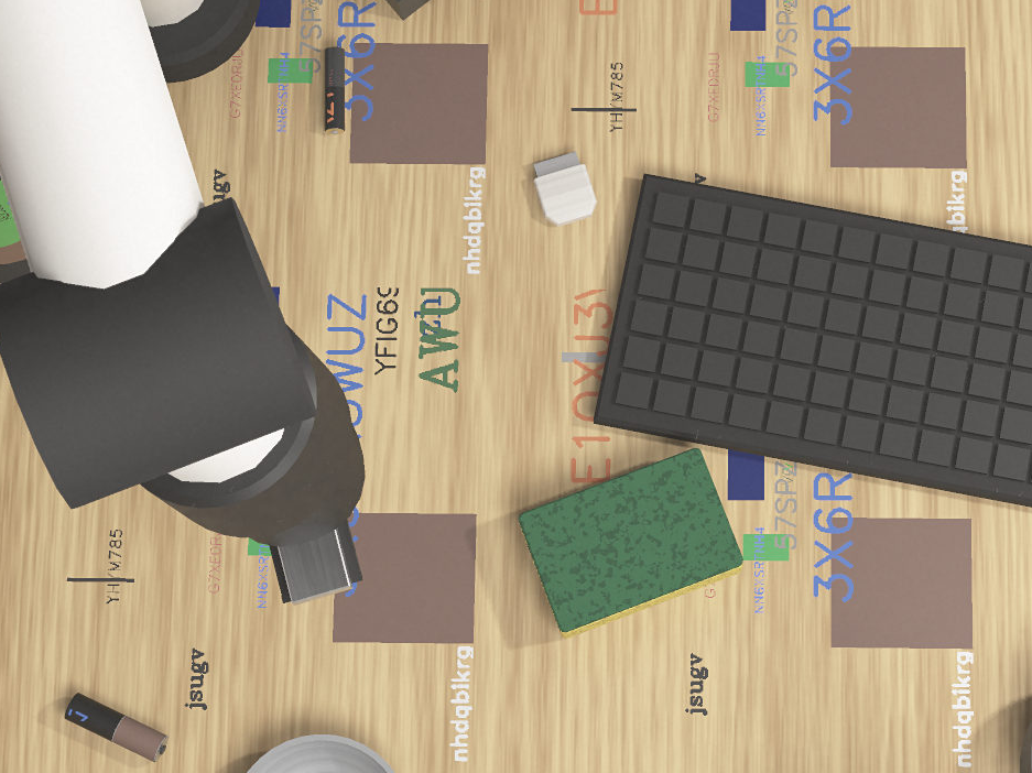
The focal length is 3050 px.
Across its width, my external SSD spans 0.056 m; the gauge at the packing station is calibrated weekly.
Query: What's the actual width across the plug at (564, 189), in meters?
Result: 0.03 m
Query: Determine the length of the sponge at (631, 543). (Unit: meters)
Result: 0.1 m
